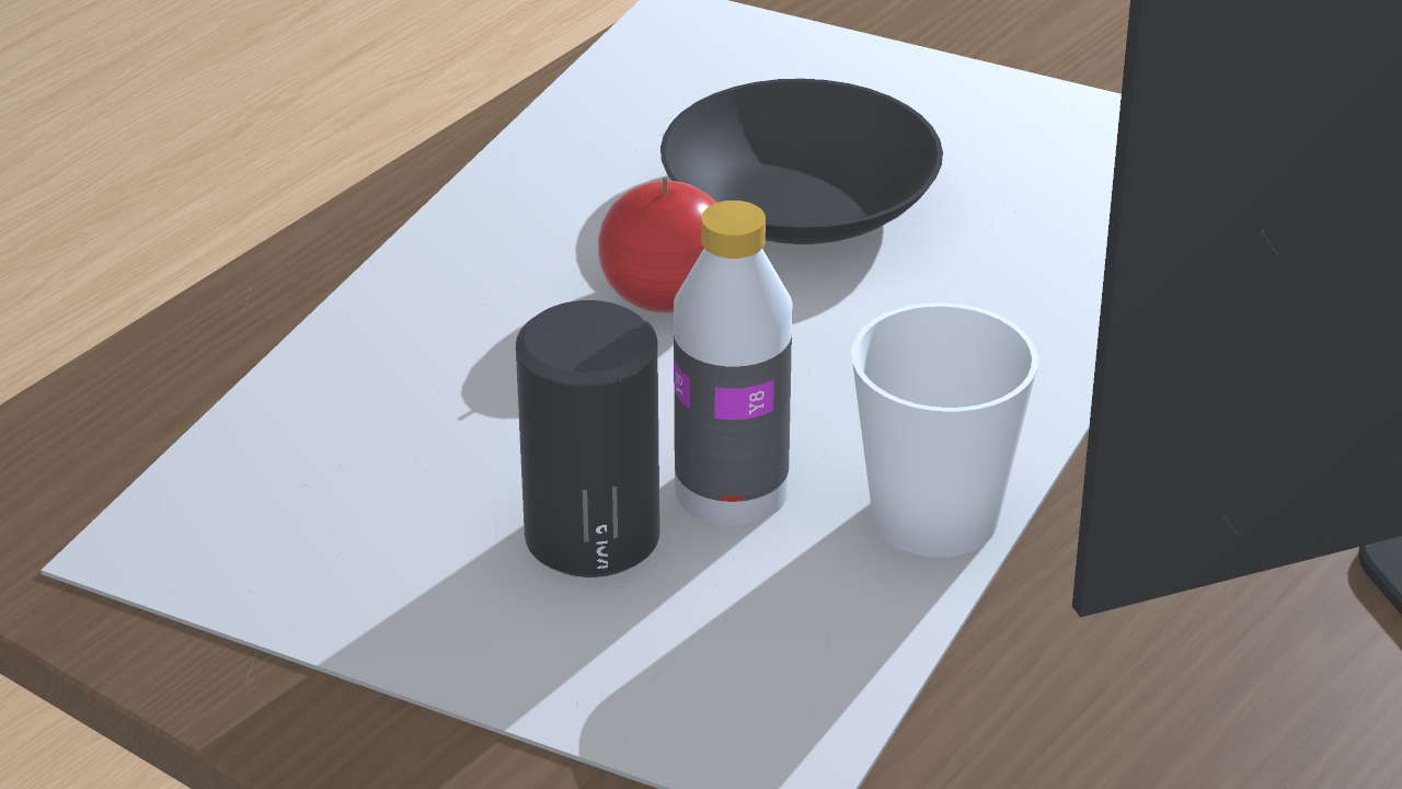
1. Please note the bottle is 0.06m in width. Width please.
0.06m
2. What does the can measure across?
0.07m
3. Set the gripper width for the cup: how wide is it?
0.08m
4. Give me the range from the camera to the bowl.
1.86m
